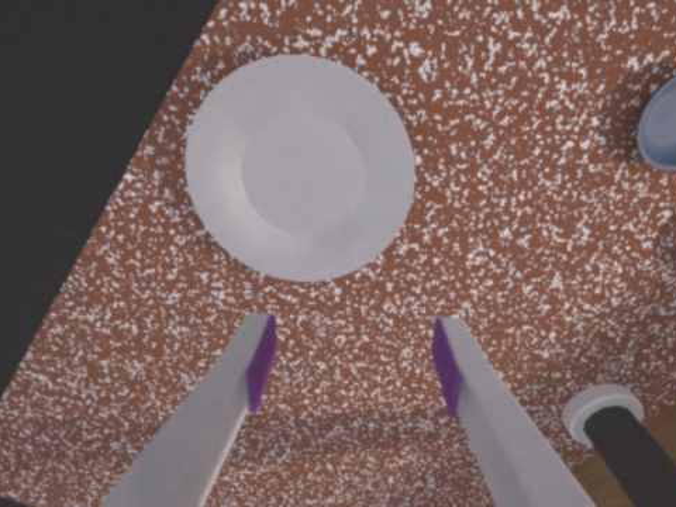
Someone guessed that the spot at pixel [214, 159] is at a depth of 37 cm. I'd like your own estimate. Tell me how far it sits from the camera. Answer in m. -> 0.309m
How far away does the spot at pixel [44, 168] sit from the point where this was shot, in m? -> 0.99m
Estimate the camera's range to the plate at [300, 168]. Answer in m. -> 0.319m
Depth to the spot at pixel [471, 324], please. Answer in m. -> 0.393m
